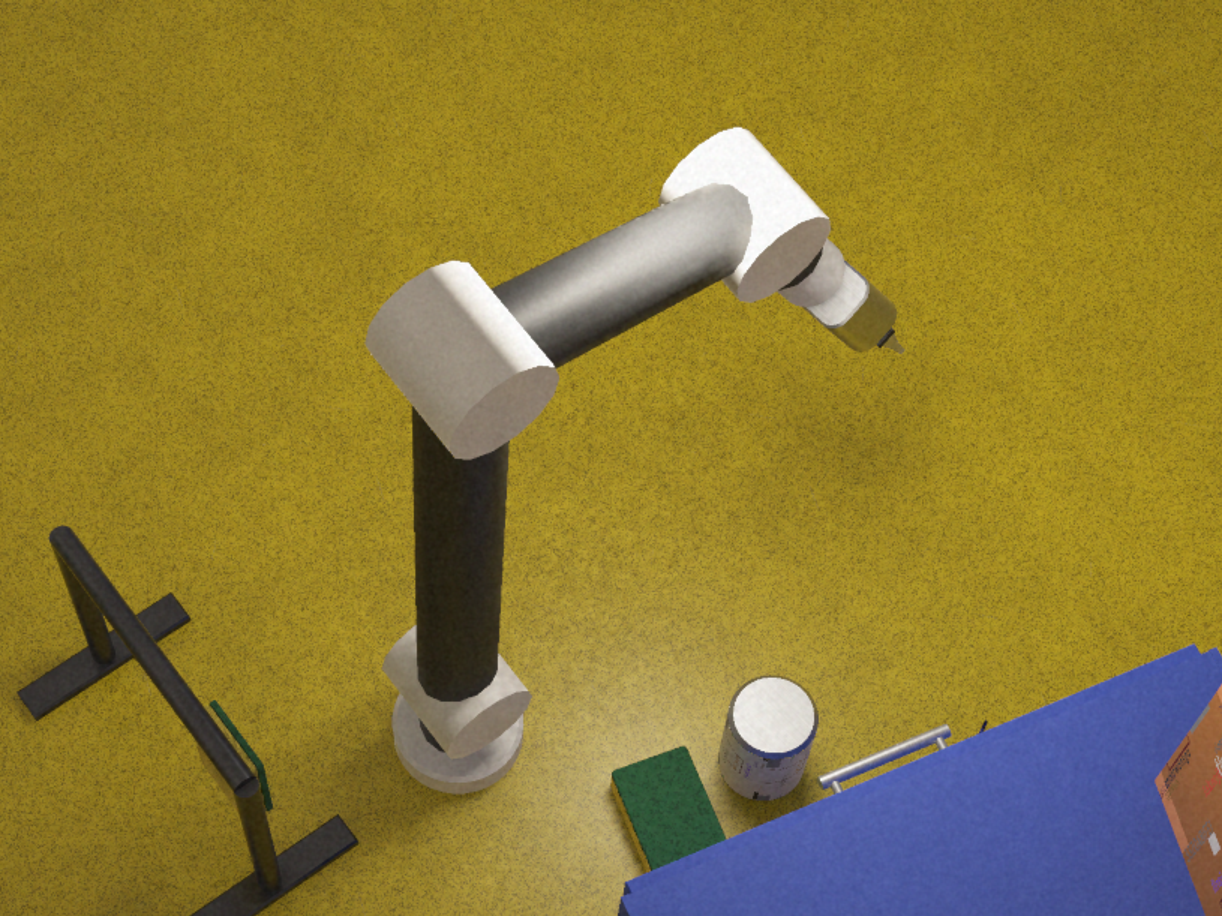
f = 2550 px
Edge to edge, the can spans 0.07 meters.
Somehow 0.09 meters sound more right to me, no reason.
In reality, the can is 0.07 meters wide.
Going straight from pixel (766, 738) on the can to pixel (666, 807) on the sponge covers 0.11 meters.
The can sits 2.08 meters from the camera.
